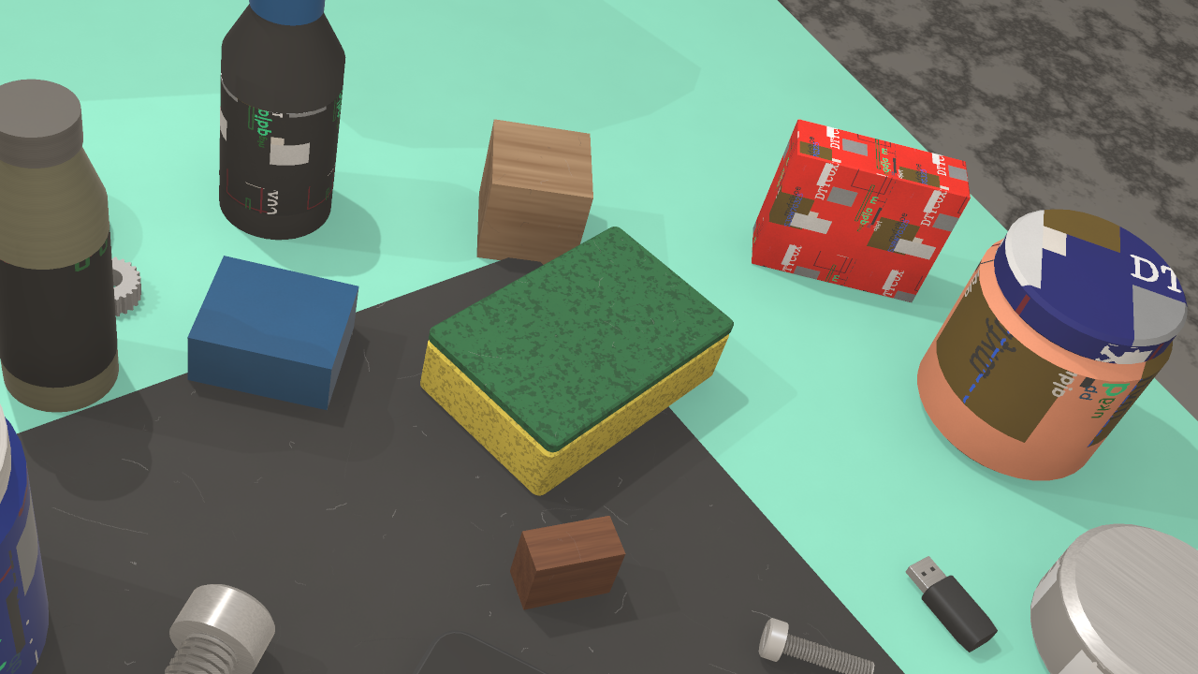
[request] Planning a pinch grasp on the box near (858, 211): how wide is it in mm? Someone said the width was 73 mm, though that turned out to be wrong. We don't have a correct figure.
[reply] 89
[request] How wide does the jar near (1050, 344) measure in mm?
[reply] 84
